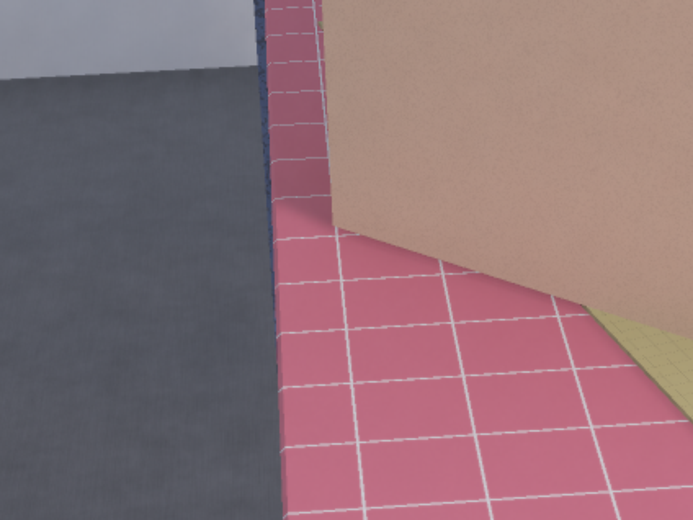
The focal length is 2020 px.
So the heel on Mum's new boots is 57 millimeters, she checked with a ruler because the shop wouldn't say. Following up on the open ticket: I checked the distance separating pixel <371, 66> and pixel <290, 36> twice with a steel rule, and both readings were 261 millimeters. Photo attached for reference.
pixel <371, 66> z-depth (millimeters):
791
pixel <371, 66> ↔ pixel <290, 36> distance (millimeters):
261
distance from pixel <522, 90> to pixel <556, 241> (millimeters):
60
